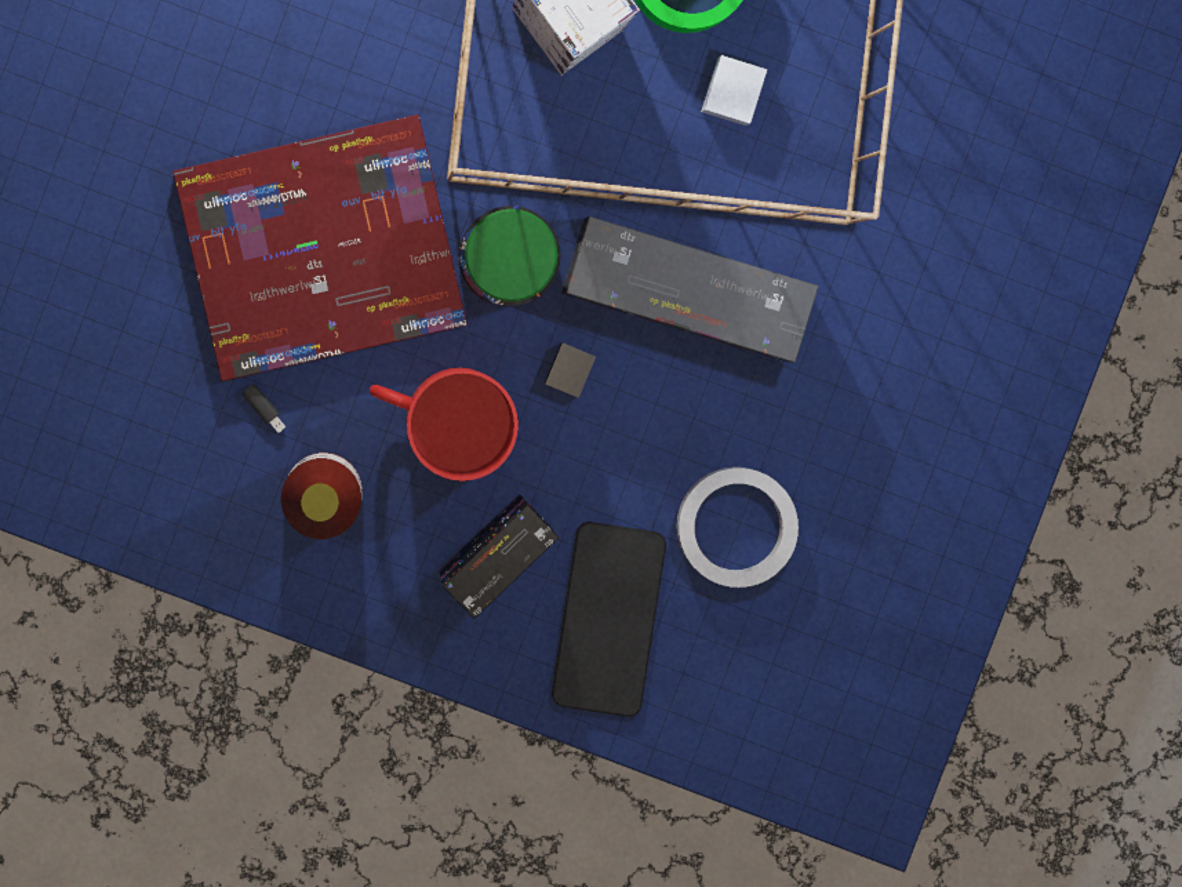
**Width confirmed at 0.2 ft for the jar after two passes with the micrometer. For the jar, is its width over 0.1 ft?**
yes

